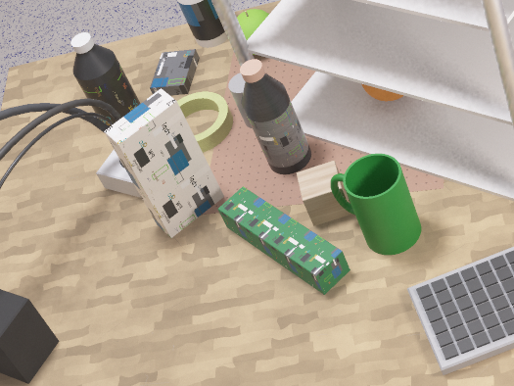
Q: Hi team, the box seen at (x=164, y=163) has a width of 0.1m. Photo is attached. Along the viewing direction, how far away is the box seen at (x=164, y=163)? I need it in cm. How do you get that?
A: Real size = 10.0 cm, as given
Opposite edges: (133, 181), (198, 144)
Size in pixels = sqrt((198 - 133)^2 + (181 - 144)^2) = 75 px
Focal length: about 1330 px
Distance from the camera = focal length * real size / size in pixels = 1330 * 10.0 / 75 = 177.3 cm
